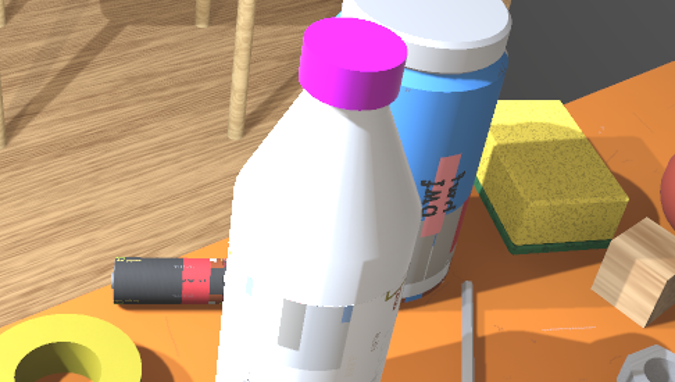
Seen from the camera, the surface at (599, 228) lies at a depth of 497 mm.
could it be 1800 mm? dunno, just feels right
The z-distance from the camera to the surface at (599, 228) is 497 mm.
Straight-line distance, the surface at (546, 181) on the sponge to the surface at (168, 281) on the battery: 201 mm.
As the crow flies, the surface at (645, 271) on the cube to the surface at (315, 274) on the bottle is 231 mm.
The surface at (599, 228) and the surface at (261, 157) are 266 mm apart.
